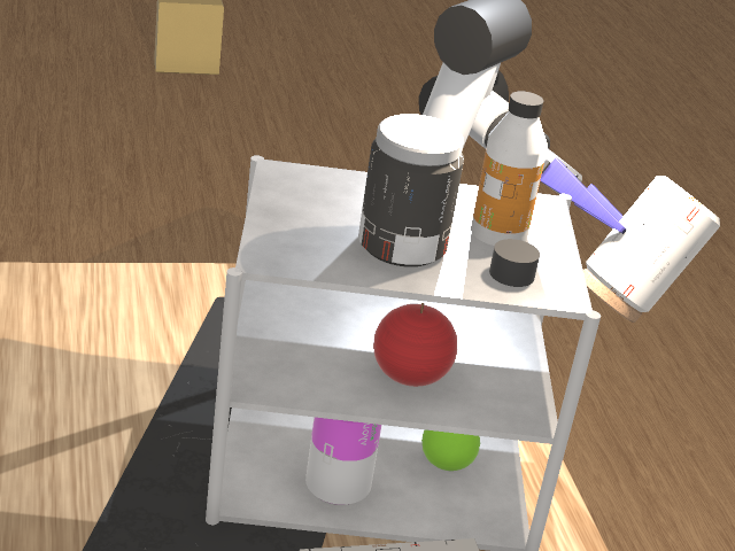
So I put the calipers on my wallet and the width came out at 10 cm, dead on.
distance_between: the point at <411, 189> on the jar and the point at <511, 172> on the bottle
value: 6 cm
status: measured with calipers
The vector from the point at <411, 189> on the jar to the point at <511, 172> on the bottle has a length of 6 cm.
